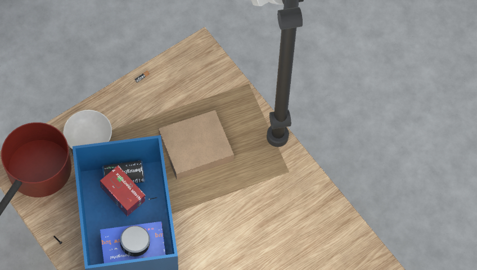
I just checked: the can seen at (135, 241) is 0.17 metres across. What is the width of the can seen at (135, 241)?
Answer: 0.17 metres
